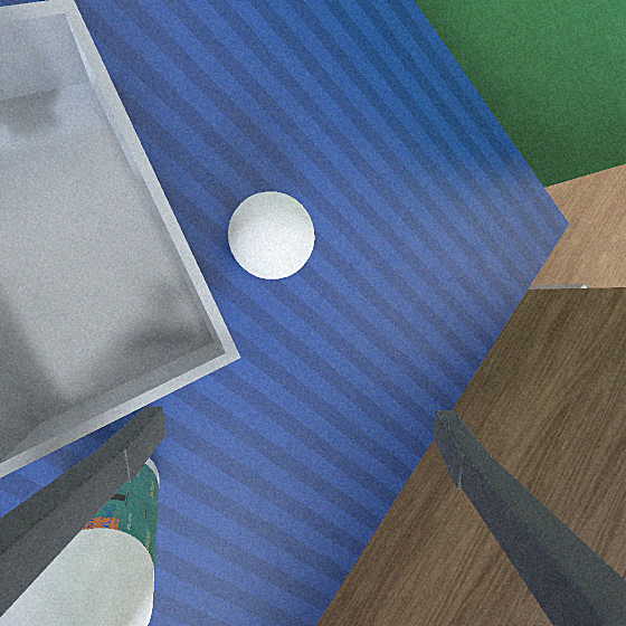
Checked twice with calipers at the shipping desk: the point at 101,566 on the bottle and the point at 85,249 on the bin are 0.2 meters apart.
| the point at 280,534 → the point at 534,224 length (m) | 0.437 |
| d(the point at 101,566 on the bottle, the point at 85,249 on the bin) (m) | 0.2 |
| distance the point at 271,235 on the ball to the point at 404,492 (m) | 0.464 |
